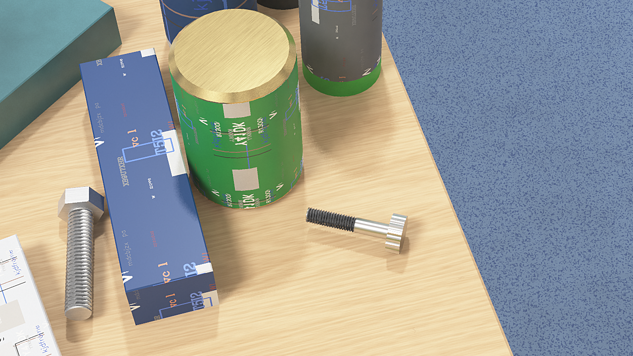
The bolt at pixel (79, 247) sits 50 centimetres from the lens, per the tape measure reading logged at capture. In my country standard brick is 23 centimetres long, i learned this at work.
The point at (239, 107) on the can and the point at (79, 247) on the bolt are 10 centimetres apart.
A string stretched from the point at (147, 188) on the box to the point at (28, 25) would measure 12 centimetres.
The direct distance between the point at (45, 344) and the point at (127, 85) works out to 14 centimetres.
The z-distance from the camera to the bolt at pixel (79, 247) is 50 centimetres.
